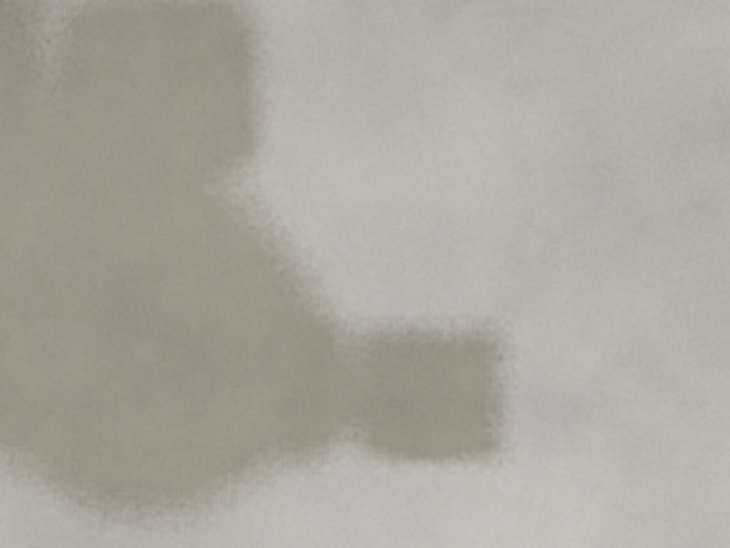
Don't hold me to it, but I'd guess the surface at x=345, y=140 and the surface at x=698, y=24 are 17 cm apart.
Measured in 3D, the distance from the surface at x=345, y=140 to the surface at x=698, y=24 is 9 cm.
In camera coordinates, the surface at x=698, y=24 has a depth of 20 cm.
